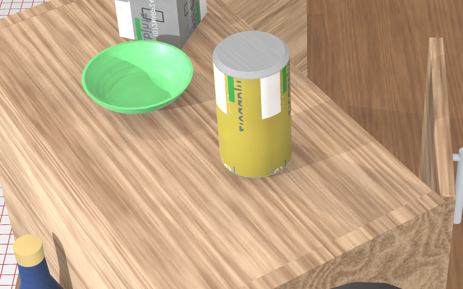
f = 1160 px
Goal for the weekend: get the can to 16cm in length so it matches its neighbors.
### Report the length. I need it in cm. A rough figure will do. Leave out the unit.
13

